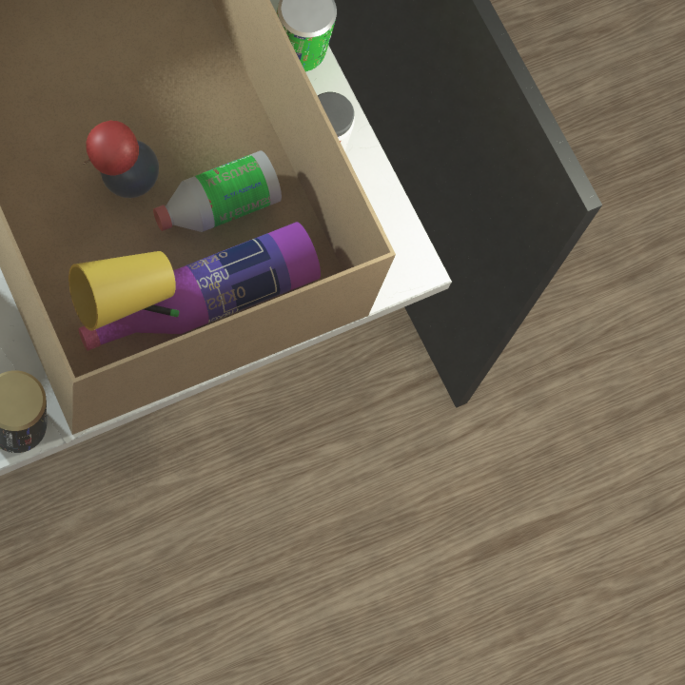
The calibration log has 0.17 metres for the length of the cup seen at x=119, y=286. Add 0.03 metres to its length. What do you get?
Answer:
0.2 metres.
